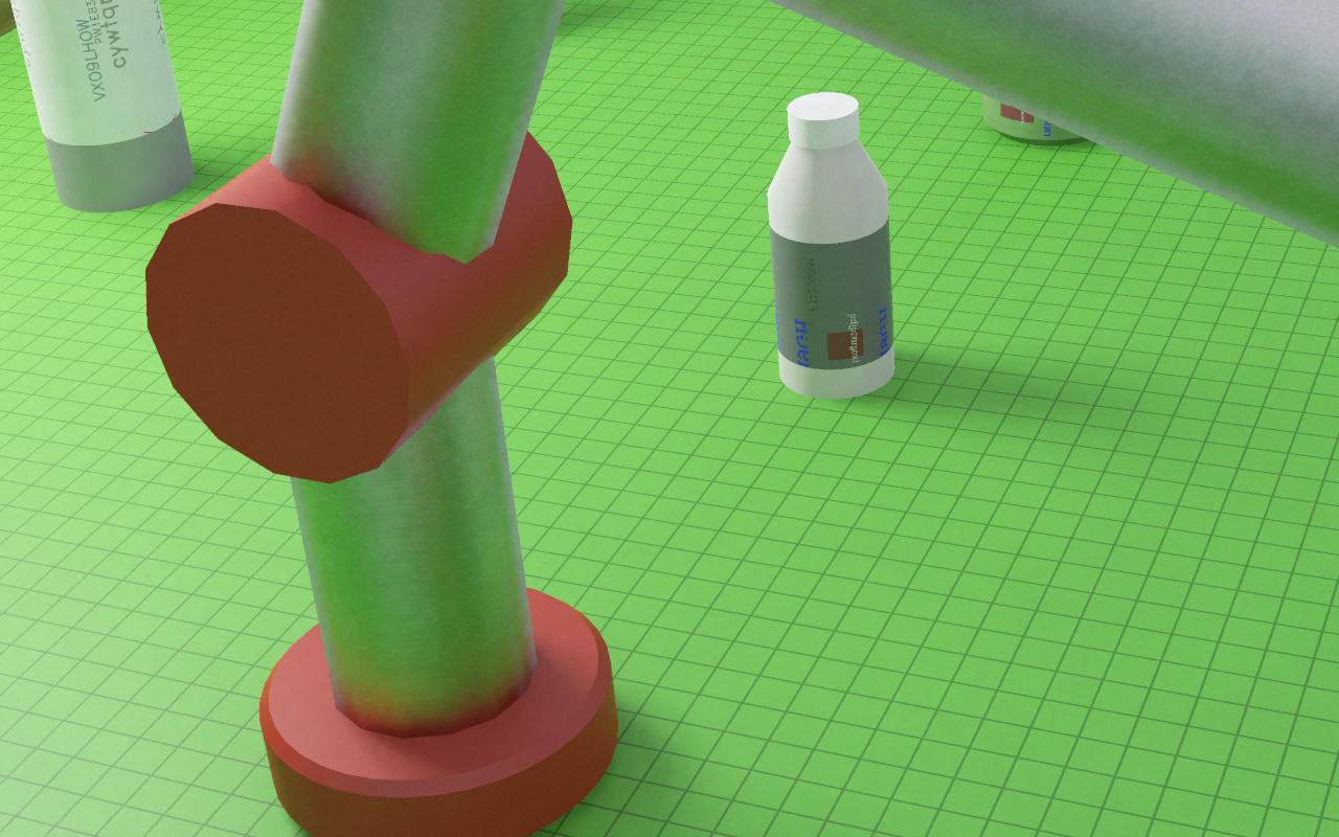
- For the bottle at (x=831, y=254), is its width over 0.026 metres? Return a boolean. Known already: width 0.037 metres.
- true
